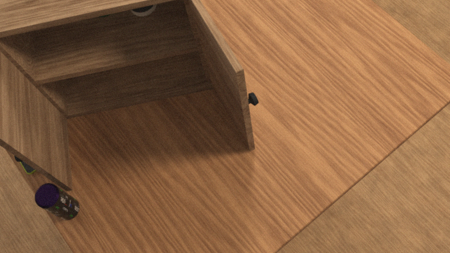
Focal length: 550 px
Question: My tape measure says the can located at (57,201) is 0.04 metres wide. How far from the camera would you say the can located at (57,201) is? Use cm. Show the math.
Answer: Actual size = 4.0 cm (from the question)
Edges: (50, 212), (64, 191)
Apparent size = sqrt((64 - 50)^2 + (212 - 191)^2) = 25 px
Distance from the camera = focal length * actual size / apparent size = 550 * 4.0 / 25 = 88.0 cm
